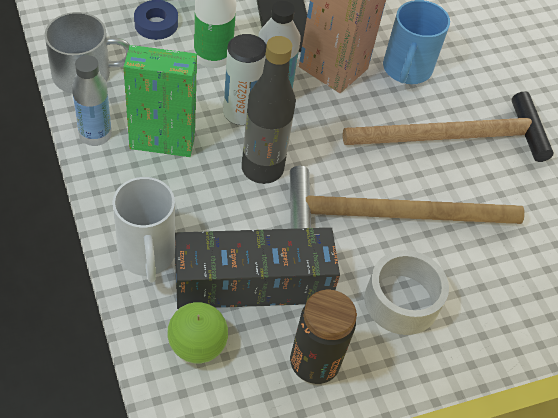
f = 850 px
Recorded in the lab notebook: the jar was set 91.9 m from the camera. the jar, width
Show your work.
91.9 m can't be right, so I'll go by the picture.
Depth ≈ 91.9 cm
Edges: (297, 328), (348, 345)
Size in the image = √((348 - 297)² + (345 - 328)²) = 54 px
Physical size = depth × size in the image / focal length = 91.9 × 54 / 850 = 5.8 cm
